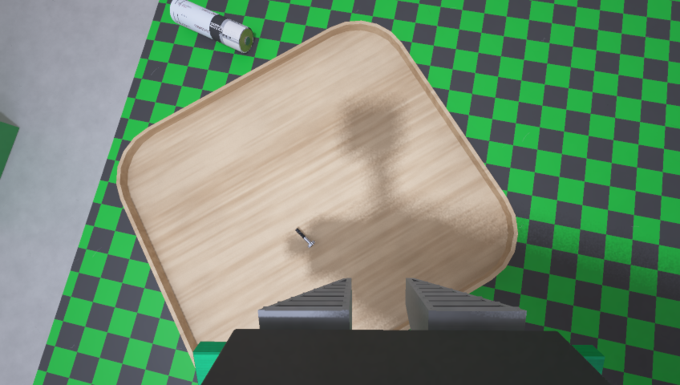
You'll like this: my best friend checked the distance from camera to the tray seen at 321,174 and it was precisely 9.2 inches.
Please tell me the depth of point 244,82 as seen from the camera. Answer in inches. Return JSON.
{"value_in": 9.7}
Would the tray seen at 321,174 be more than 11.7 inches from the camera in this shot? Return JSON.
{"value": false}
